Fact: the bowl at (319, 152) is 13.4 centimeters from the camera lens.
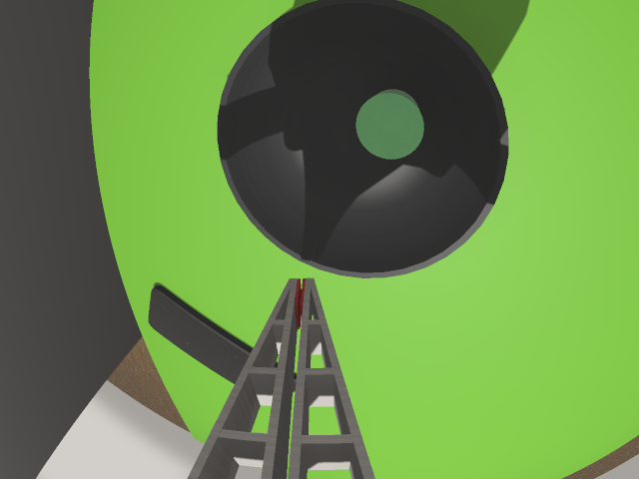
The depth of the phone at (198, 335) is 24.5 centimeters.
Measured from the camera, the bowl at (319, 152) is 13.4 centimeters away.
